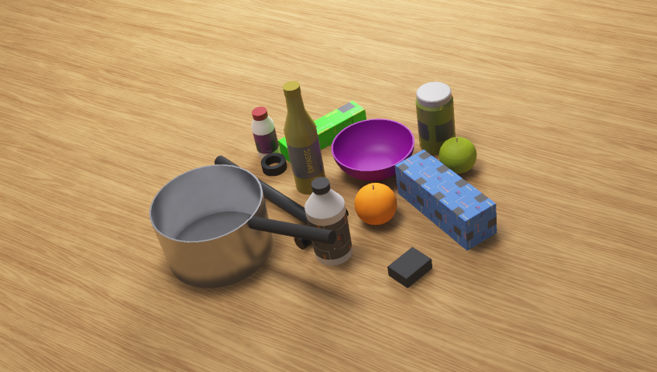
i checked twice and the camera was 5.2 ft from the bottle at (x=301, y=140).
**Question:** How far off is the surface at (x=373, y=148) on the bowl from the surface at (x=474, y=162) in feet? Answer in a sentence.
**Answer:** As the crow flies, the surface at (x=373, y=148) on the bowl to the surface at (x=474, y=162) is 0.7 ft.

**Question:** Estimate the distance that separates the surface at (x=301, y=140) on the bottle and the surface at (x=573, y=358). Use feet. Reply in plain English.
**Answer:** Straight-line distance, the surface at (x=301, y=140) on the bottle to the surface at (x=573, y=358): 2 ft.

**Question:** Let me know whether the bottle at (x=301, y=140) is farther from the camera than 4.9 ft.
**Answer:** Yes.

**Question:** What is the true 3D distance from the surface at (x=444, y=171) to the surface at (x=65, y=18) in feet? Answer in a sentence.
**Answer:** Measured in 3D, the distance from the surface at (x=444, y=171) to the surface at (x=65, y=18) is 4.2 ft.

